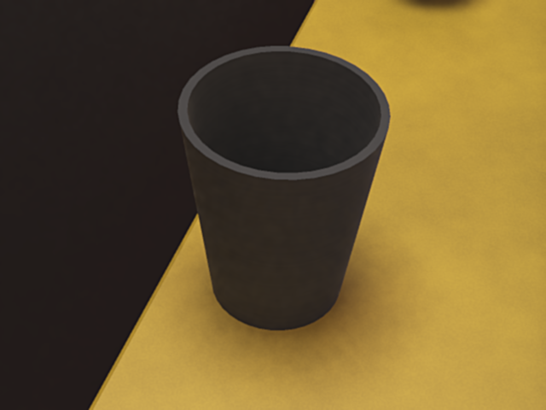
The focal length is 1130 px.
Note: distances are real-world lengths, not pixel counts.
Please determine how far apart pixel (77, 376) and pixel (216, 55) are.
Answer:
Just about 477mm.
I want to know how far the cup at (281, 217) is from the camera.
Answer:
358mm, roughly.
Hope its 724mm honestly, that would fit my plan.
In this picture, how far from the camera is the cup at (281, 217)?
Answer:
Its depth is about 358mm.
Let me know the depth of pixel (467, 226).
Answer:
I'd estimate 450mm.
